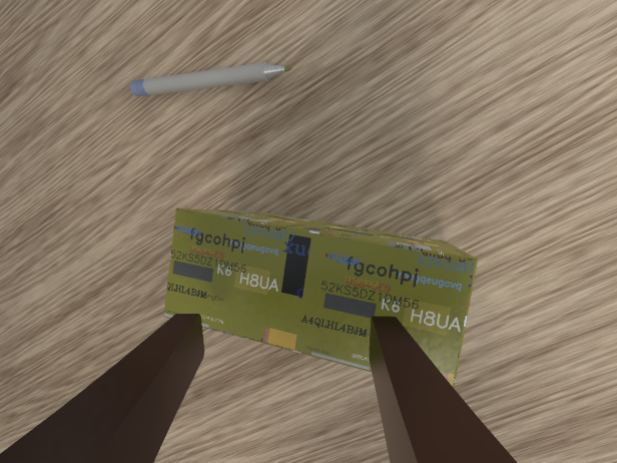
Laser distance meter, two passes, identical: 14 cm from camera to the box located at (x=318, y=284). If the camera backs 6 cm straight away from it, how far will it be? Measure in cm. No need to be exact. 20 cm
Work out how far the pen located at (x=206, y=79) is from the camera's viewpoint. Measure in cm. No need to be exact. 26 cm
